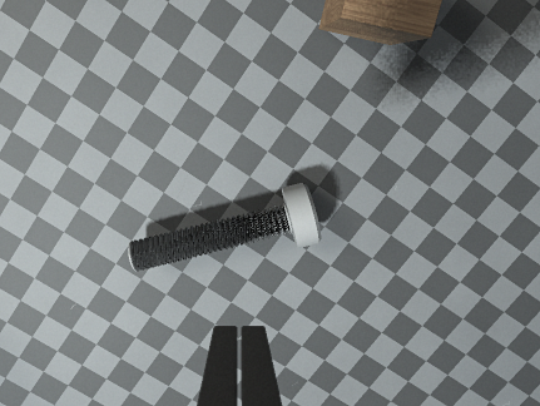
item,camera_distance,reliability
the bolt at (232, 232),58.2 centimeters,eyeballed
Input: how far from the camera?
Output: about 26.1 centimeters
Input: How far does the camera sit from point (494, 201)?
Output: about 29.7 centimeters
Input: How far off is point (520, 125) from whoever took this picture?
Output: about 28.3 centimeters
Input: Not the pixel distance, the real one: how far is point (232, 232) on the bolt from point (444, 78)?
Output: about 16 centimeters
